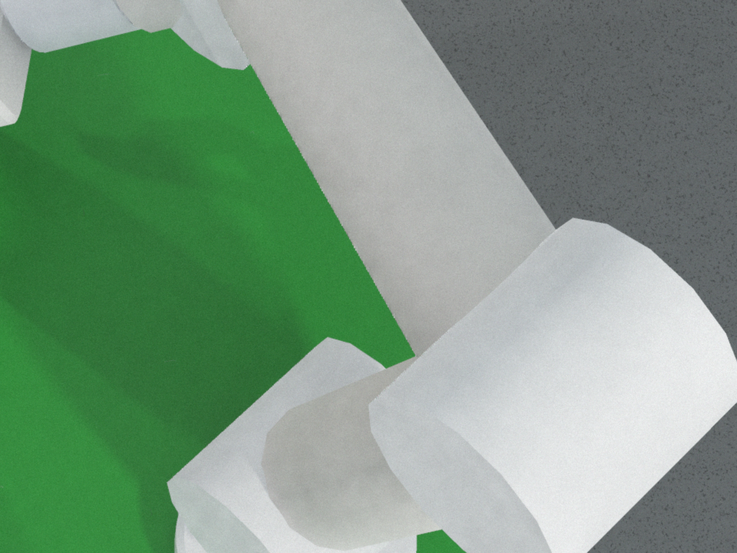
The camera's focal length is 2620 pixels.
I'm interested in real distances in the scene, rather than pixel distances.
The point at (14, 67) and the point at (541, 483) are 0.48 metres apart.
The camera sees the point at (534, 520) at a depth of 0.94 metres.
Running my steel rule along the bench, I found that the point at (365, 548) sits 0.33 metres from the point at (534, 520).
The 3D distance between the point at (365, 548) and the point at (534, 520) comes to 0.33 metres.
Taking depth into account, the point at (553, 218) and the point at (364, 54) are 1.25 metres apart.
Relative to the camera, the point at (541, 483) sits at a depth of 0.93 metres.
